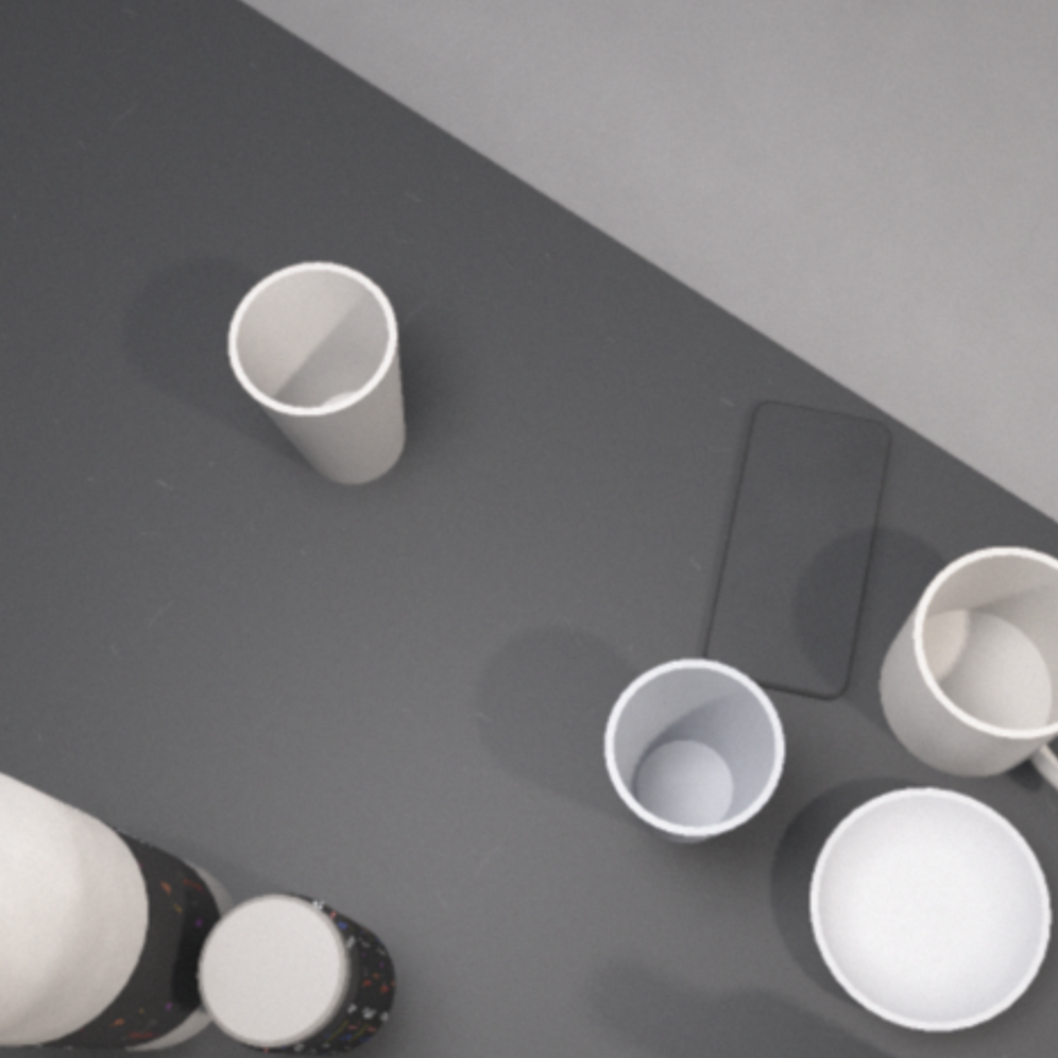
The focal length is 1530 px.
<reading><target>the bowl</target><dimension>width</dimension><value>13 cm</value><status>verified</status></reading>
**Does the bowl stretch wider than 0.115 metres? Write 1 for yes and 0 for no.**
1

